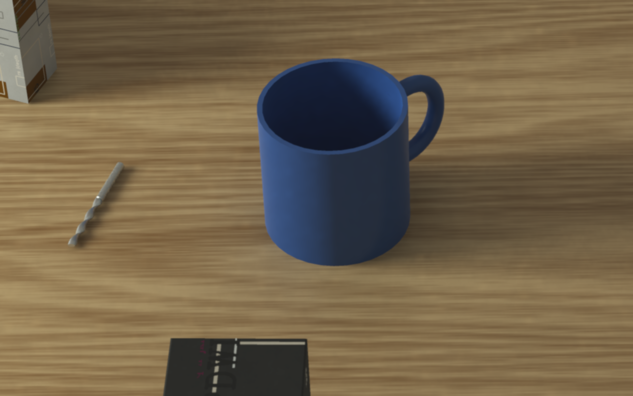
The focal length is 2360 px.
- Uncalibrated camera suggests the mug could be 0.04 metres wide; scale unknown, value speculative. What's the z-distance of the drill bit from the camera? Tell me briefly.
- The distance between the lens and the drill bit is 1.38 metres.
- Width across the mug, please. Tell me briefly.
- The width of the mug is 0.09 metres.
